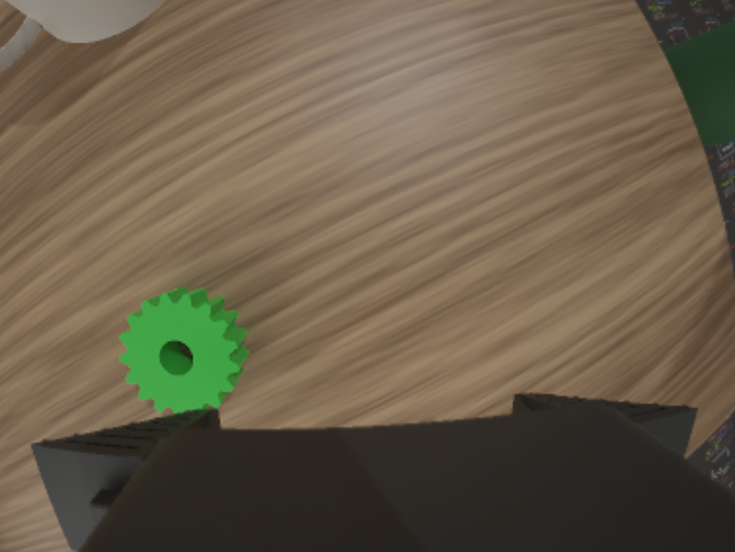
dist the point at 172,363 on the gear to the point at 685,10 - 2.094 m.
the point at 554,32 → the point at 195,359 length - 0.218 m.
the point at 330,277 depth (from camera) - 0.16 m.
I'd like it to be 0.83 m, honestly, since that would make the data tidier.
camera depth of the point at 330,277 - 0.16 m.
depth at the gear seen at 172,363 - 0.141 m.
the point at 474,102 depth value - 0.162 m.
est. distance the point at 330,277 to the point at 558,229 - 0.104 m.
